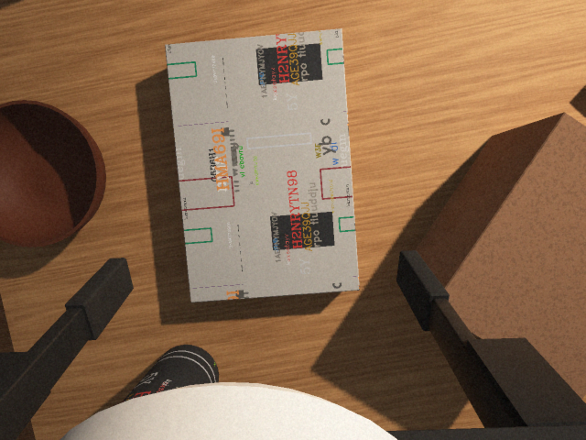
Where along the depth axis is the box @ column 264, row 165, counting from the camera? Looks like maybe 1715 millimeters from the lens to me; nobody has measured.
297 millimeters.
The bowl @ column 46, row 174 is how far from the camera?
334 millimeters.
